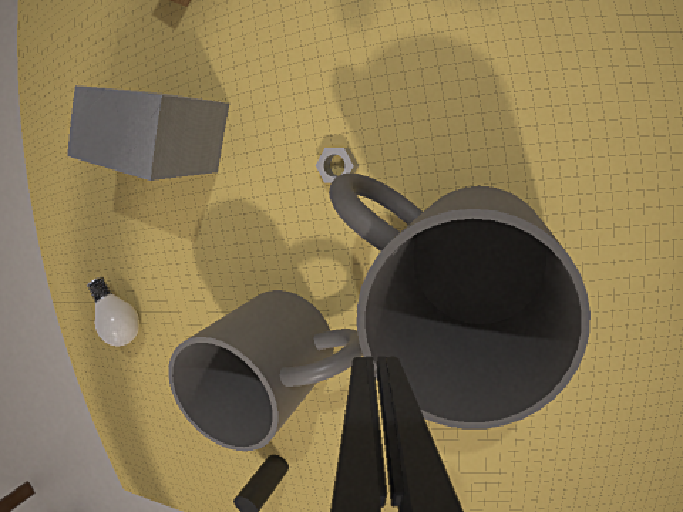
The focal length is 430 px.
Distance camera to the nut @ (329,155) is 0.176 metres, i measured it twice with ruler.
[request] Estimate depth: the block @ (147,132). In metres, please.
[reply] 0.155 metres.
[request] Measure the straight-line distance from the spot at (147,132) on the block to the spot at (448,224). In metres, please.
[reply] 0.128 metres.
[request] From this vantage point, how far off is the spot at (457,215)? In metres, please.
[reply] 0.098 metres.
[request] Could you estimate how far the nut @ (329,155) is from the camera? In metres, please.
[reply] 0.176 metres.
